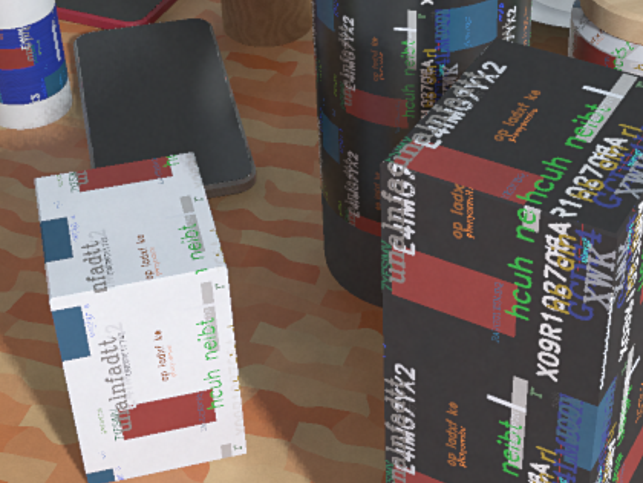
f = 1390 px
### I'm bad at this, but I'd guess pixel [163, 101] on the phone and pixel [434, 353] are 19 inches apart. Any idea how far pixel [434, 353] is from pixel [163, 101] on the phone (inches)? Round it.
14

